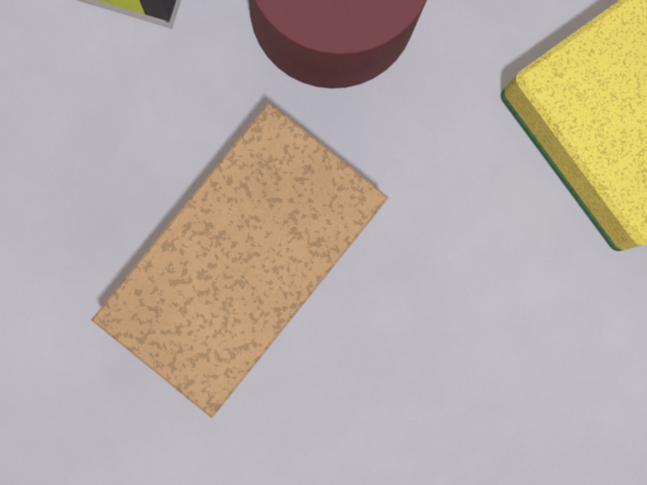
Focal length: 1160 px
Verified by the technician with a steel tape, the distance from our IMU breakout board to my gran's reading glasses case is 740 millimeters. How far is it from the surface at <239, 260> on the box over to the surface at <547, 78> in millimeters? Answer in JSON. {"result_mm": 121}
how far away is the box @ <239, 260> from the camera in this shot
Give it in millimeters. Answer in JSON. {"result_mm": 382}
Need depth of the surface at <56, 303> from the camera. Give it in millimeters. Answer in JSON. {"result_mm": 414}
